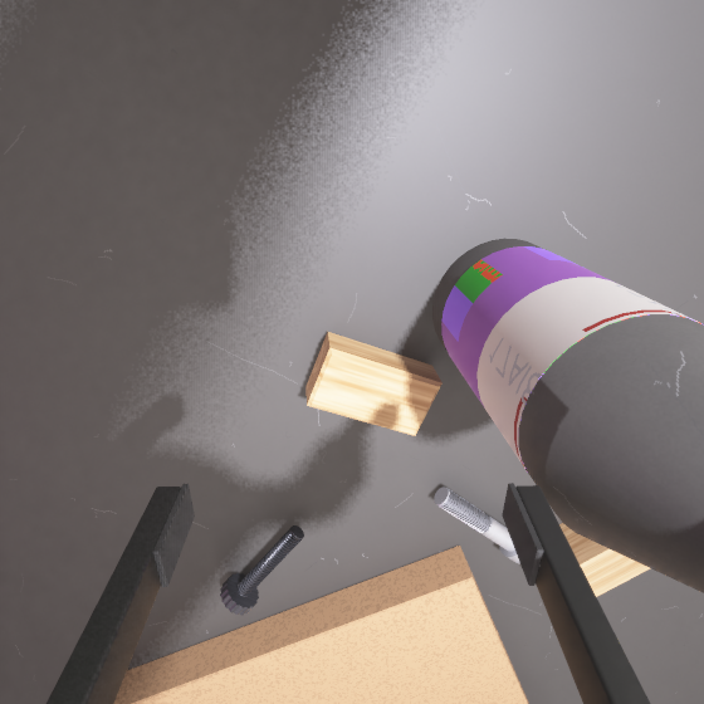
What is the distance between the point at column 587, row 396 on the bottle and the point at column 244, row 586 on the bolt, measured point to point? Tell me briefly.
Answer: Around 0.203m.
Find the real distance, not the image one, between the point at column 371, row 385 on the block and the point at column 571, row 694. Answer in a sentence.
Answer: It's about 0.298m.
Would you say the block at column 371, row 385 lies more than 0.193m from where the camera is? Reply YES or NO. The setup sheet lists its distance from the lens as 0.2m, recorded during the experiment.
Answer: YES.
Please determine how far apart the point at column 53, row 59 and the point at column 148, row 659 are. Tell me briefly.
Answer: 0.312m
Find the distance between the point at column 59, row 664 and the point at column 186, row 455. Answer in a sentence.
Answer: It comes to 0.172m.
